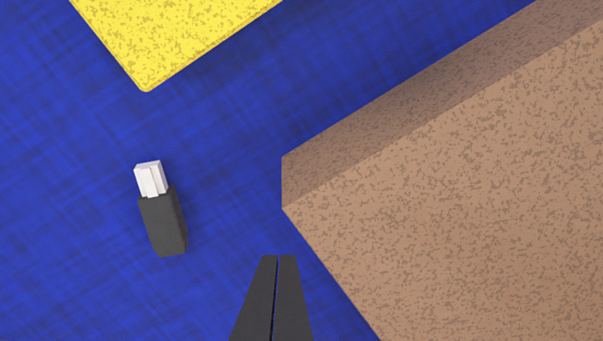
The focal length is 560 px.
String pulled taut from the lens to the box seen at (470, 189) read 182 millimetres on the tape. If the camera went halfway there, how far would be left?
91 millimetres
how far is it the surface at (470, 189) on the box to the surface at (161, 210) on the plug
117 millimetres
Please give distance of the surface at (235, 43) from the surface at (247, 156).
45 millimetres
